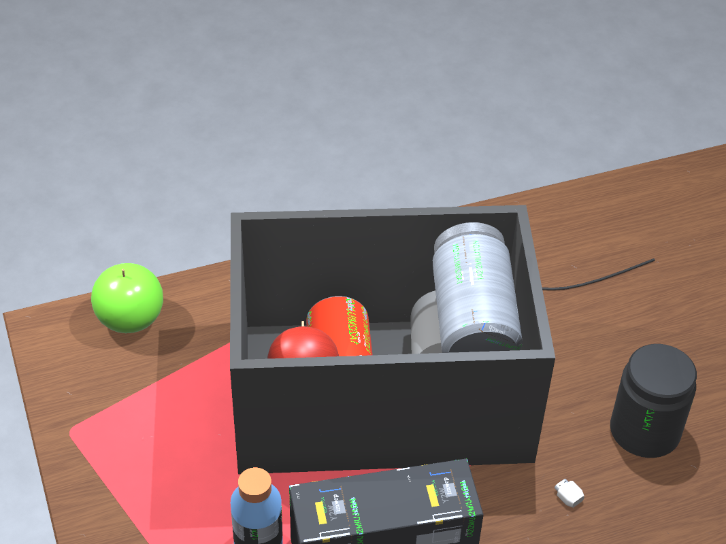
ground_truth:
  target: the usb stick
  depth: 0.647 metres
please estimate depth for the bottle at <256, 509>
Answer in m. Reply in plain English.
The depth is 1.29m.
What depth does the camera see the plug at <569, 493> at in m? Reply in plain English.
1.4m from the camera.
